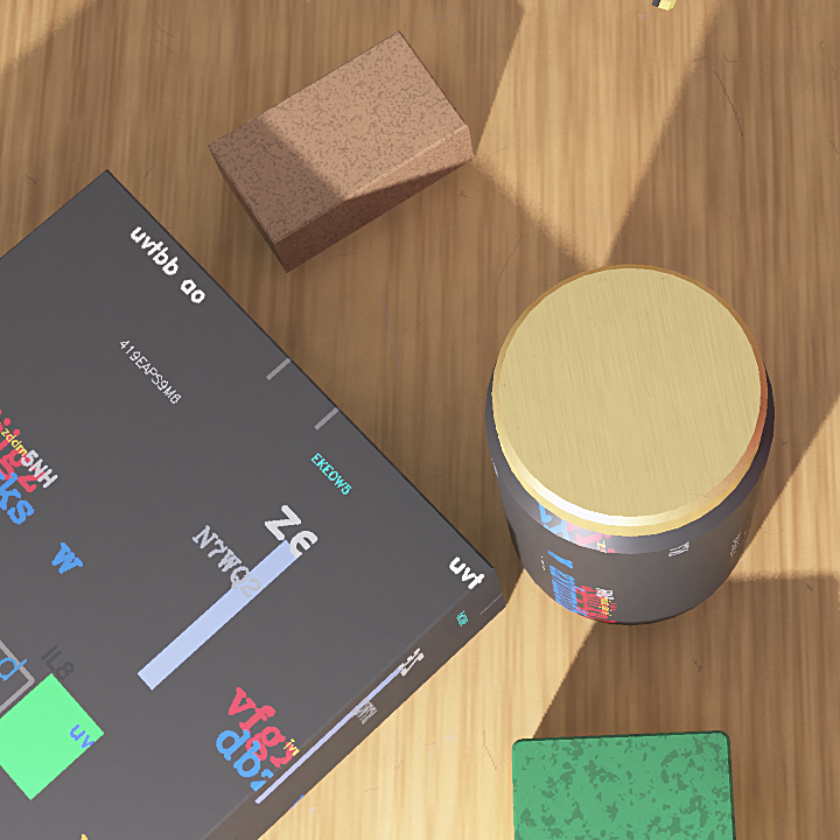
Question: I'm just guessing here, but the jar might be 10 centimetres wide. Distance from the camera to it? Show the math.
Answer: Real size ≈ 7.8 cm
Edge pixels: (486, 408), (762, 478)
Size in the image = √((762 - 486)² + (478 - 408)²) = 285 px
Focal length ≈ 1930 px
Depth = focal length × real size / size in the image = 1930 × 7.8 / 285 = 52.8 cm
